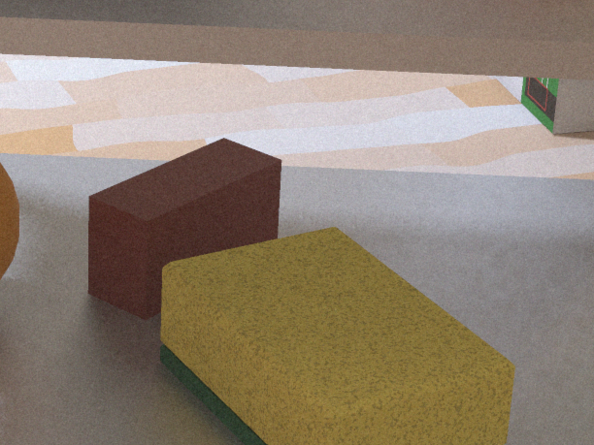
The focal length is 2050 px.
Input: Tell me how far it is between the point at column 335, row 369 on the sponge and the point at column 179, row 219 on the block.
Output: The distance from the point at column 335, row 369 on the sponge to the point at column 179, row 219 on the block is 0.105m.
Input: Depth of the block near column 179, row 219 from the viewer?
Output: Along the camera's viewing axis, the block near column 179, row 219 is 0.633m out.
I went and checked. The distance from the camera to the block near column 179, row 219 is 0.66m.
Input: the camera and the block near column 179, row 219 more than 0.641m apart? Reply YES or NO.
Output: YES
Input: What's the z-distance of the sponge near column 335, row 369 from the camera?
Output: In camera coordinates, the sponge near column 335, row 369 has a depth of 0.571m.
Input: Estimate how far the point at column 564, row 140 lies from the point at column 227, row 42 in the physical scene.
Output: Measured in 3D, the distance from the point at column 227, row 42 to the point at column 564, row 140 is 0.368m.
